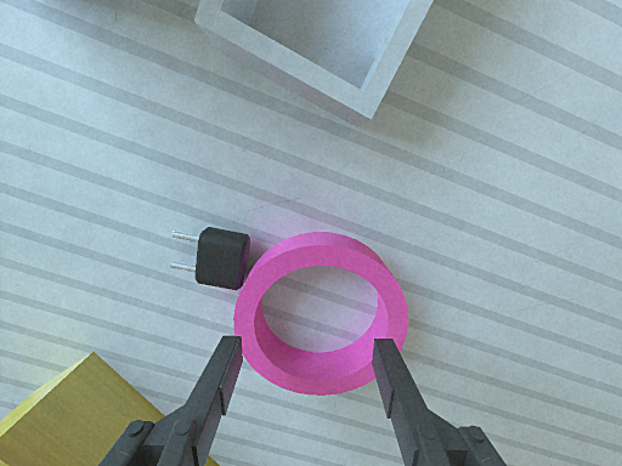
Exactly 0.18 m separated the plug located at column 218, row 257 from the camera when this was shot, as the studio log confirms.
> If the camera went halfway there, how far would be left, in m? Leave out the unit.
0.09
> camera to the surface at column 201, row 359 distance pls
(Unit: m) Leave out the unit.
0.23
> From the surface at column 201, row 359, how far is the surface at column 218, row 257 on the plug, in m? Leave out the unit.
0.109
